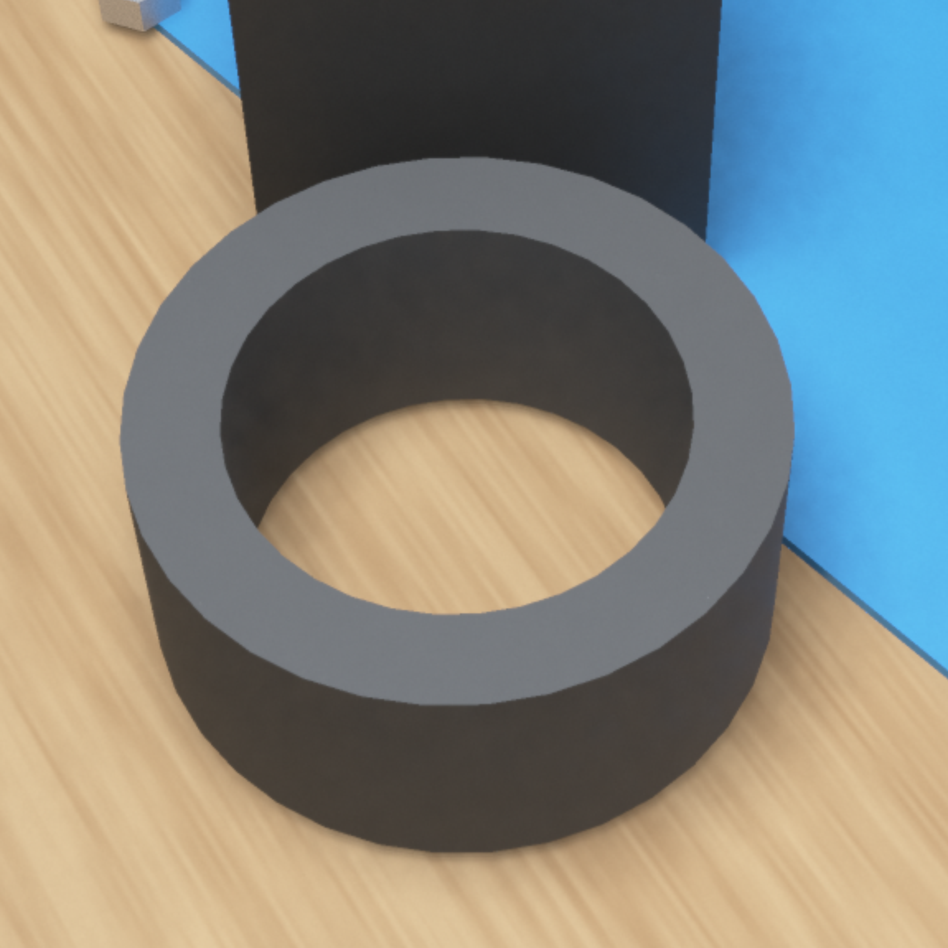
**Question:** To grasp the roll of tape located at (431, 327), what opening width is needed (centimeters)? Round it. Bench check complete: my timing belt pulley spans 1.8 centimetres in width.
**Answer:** I'd put it at 10 centimetres.

